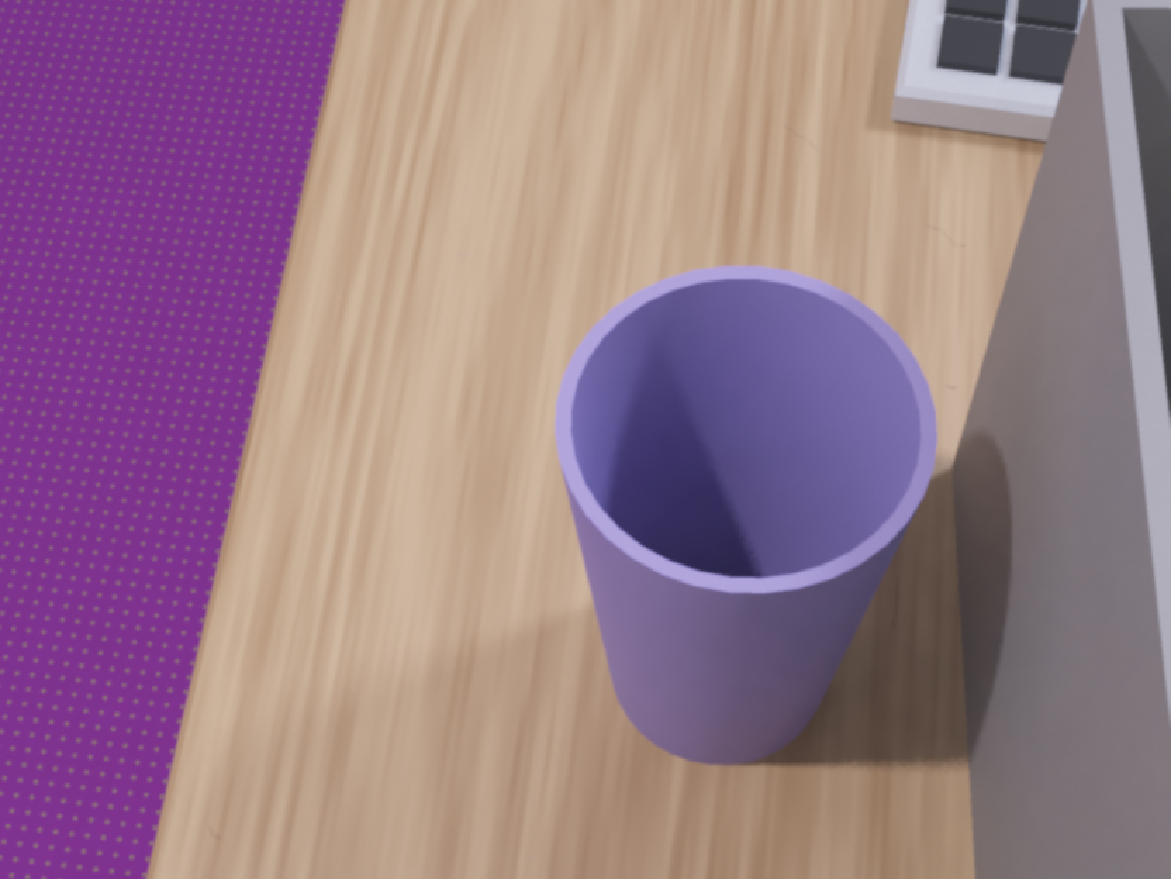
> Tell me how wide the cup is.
6.9 cm.
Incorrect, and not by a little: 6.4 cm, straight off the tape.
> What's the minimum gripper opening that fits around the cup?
6.4 cm.
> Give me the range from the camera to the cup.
43.6 cm.
